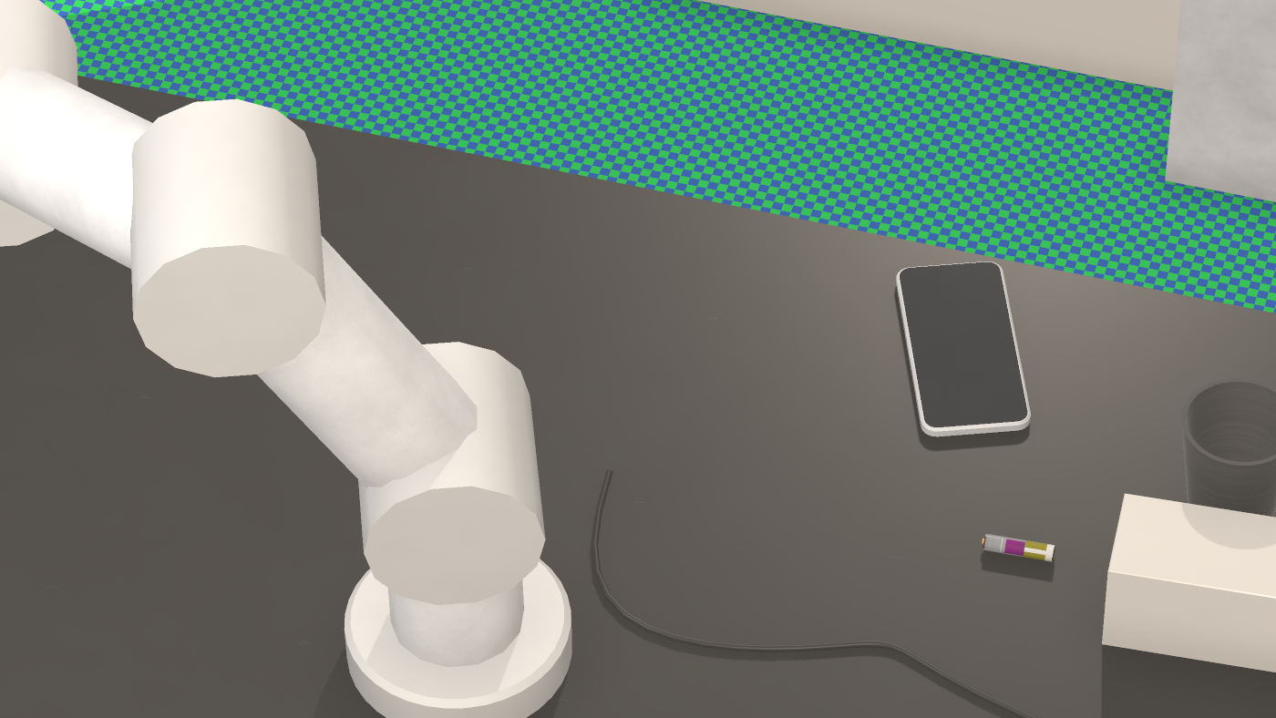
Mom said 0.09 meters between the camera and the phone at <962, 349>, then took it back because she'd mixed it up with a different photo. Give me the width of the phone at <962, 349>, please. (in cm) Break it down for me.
Distance from the camera ≈ 318.3 cm
Opposite edges: (908, 358), (1015, 339)
Size in pixels = √((1015 - 908)² + (358 - 339)²) = 109 px
Focal length ≈ 4940 px
True size = distance from the camera × size in pixels / focal length = 318.3 × 109 / 4940 = 7.0 cm
